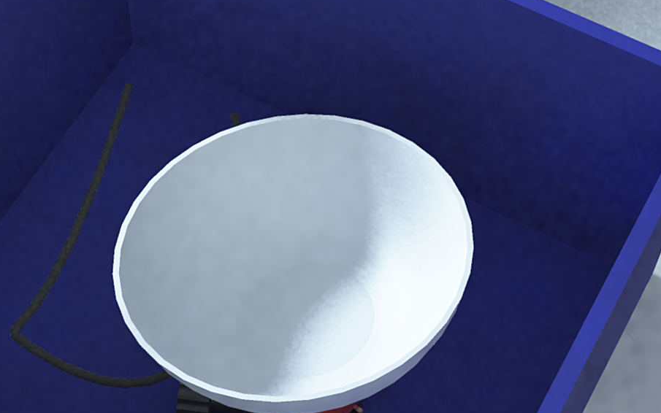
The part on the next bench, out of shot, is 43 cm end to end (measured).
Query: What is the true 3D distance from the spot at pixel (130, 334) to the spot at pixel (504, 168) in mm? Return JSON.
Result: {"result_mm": 259}
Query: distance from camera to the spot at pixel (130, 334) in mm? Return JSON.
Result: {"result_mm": 1072}
